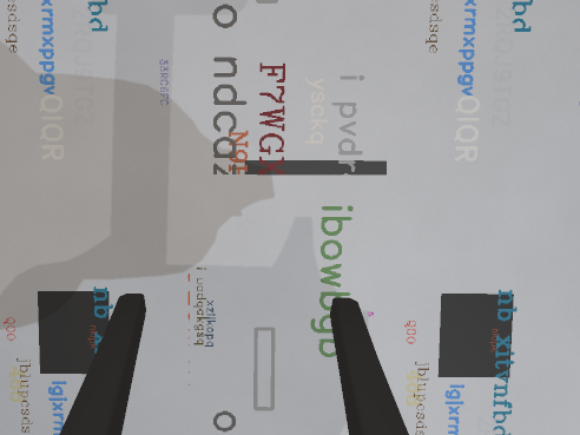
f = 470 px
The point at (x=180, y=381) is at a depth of 163mm.
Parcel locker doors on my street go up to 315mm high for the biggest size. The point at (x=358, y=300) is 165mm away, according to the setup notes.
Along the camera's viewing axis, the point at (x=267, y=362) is 165mm out.
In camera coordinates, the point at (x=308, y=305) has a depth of 164mm.
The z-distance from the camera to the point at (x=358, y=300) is 165mm.
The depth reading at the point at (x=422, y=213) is 163mm.
